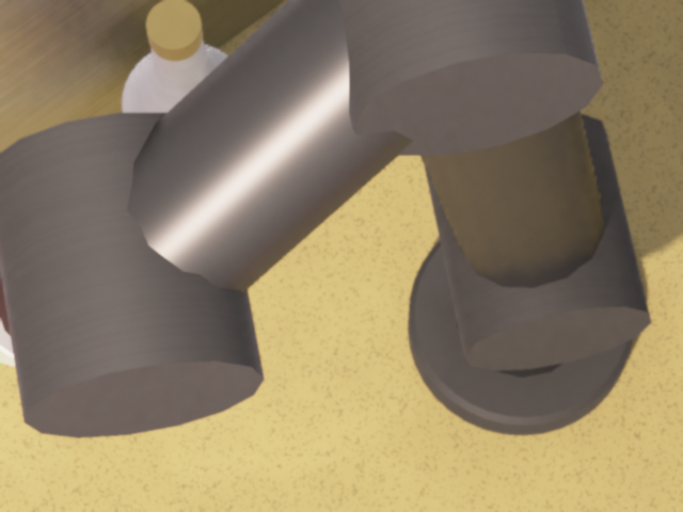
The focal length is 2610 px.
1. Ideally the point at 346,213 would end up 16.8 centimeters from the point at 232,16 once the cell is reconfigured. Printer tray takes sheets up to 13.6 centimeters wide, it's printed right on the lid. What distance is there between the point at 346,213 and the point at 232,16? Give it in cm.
roughly 15 centimeters
